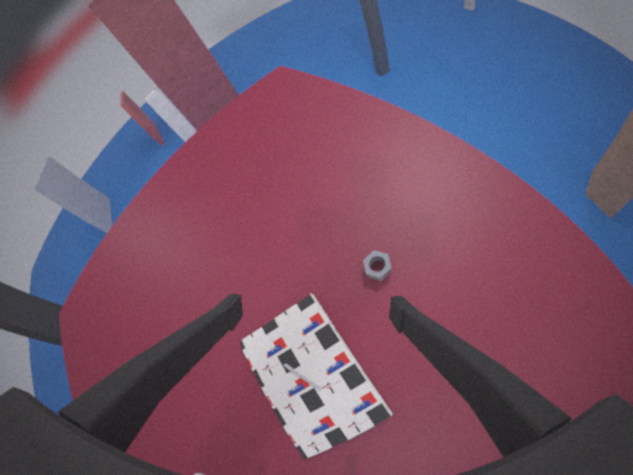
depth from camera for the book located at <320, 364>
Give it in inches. about 11.4in
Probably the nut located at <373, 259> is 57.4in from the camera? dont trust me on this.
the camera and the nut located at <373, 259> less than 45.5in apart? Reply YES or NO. YES
